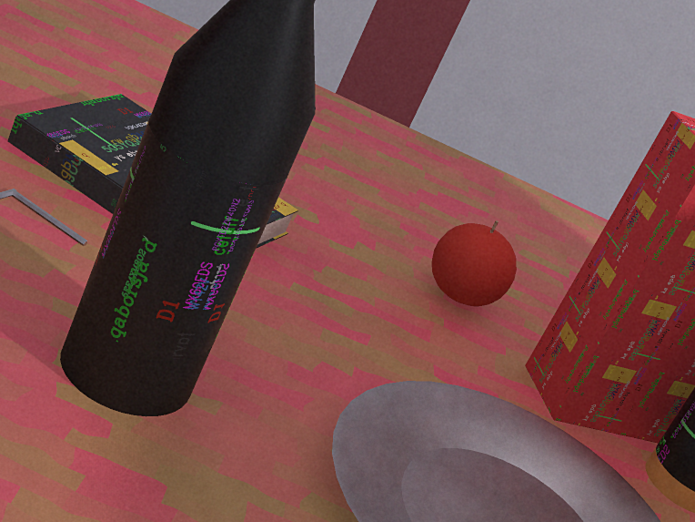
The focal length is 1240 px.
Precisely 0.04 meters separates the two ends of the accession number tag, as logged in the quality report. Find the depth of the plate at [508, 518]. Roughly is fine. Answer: Approximately 0.73 meters
